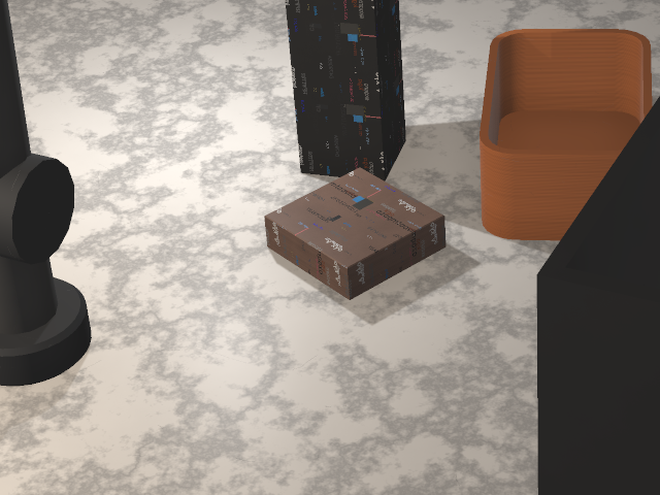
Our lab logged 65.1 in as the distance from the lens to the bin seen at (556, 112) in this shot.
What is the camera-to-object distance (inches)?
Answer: 65.1 in.
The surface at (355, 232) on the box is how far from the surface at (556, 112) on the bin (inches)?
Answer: 10.9 in.
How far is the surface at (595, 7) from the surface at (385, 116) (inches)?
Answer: 13.9 in.
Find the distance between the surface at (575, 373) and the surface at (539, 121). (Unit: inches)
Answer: 22.1 in.
